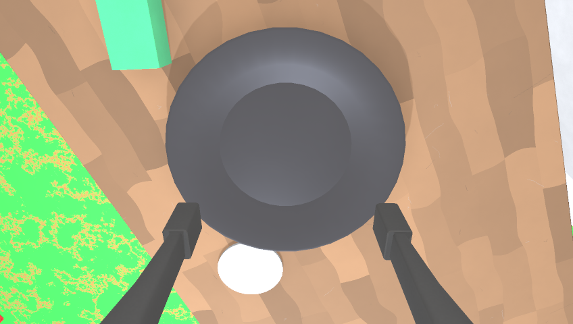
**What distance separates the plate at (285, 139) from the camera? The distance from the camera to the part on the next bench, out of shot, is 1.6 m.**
About 0.39 m.

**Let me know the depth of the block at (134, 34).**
About 0.312 m.

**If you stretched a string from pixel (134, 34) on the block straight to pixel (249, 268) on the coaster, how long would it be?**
About 0.317 m.

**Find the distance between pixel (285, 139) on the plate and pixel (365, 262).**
About 0.211 m.

